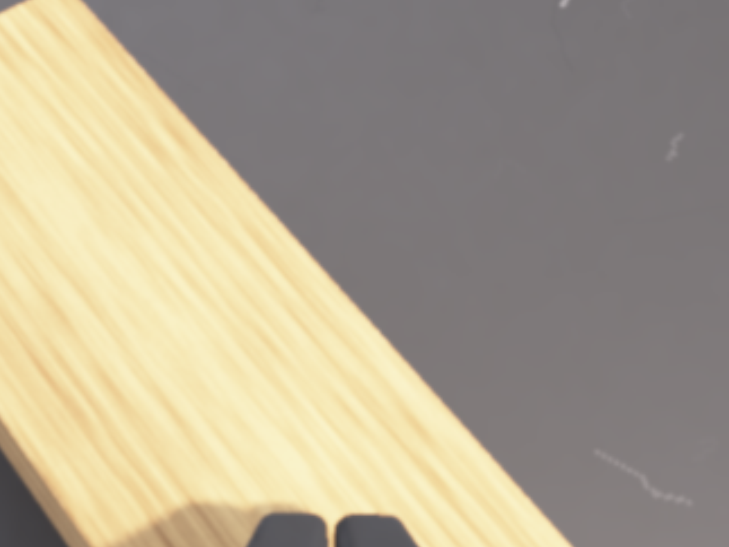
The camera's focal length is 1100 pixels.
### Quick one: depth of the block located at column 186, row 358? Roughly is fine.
5 in.

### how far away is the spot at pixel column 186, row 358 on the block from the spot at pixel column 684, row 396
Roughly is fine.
3 in.

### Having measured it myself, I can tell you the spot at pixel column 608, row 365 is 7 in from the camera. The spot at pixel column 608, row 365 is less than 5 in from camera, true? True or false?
False.

